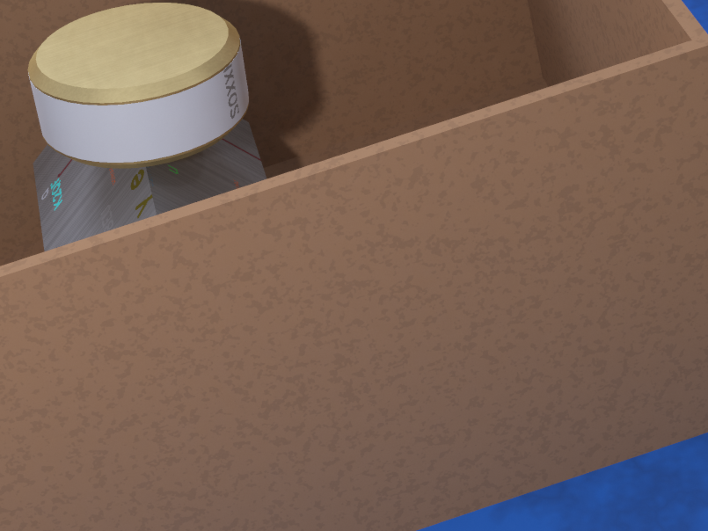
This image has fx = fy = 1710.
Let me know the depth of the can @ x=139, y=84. roughly 25.8 inches
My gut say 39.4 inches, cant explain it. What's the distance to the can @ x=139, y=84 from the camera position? roughly 25.8 inches
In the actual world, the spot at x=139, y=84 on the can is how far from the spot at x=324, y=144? roughly 7.7 inches
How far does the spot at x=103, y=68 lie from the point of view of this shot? roughly 26.4 inches
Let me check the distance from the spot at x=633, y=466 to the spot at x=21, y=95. roughly 13.1 inches
